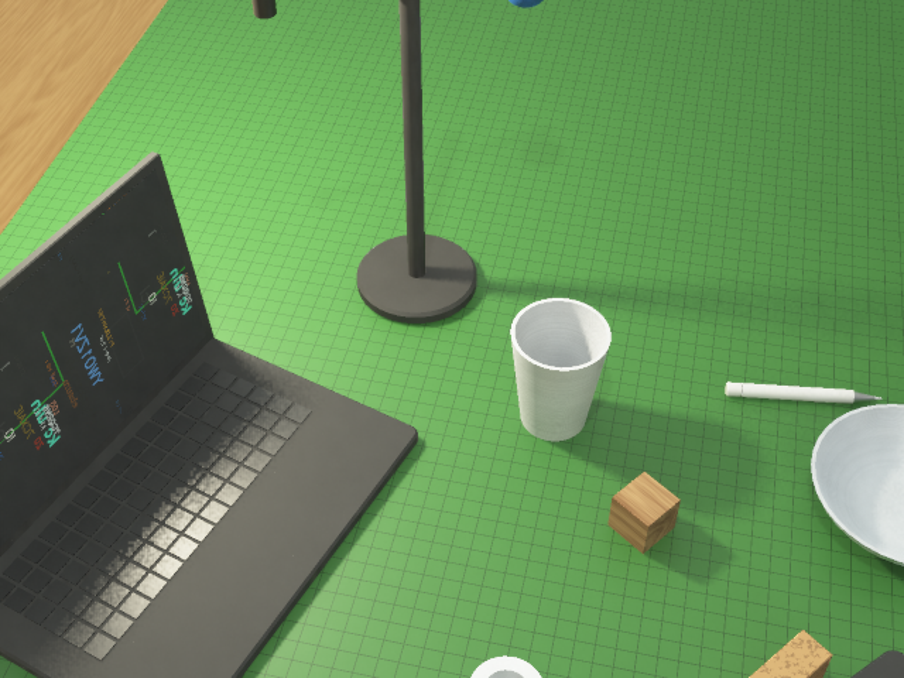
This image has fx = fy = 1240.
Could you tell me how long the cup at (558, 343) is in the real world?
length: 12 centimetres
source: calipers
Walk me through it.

True size ≈ 12.0 cm (as stated)
So the length is 12.0 cm.
